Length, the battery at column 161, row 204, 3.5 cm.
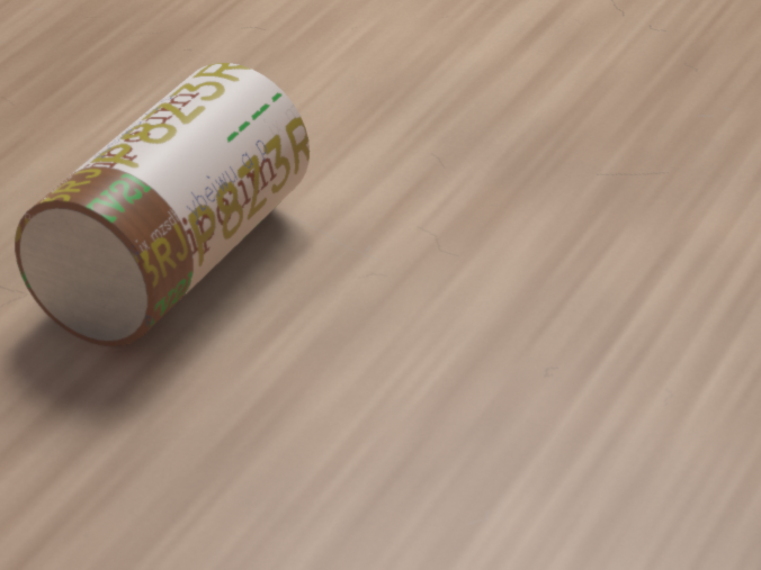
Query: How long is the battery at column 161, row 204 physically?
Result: It's 3.5 cm long.
